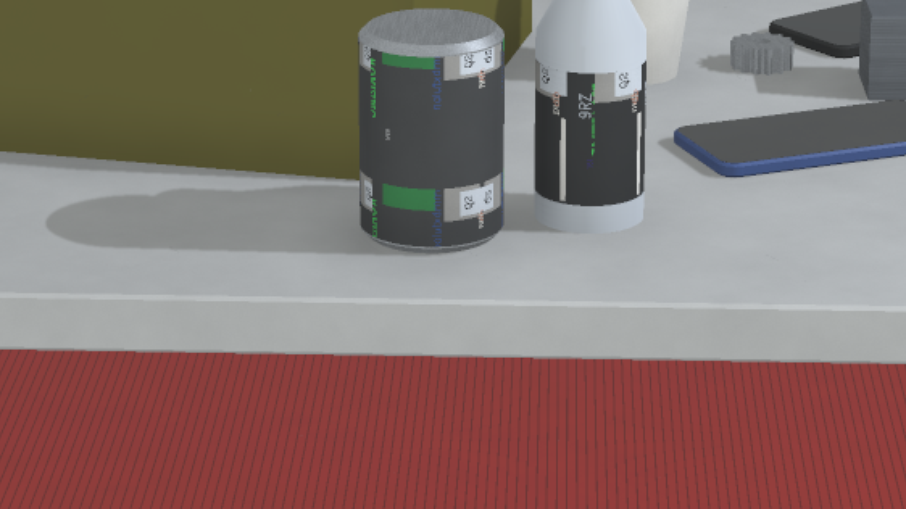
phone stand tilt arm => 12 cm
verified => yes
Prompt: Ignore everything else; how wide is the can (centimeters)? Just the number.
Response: 7

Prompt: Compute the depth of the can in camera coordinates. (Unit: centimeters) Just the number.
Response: 152

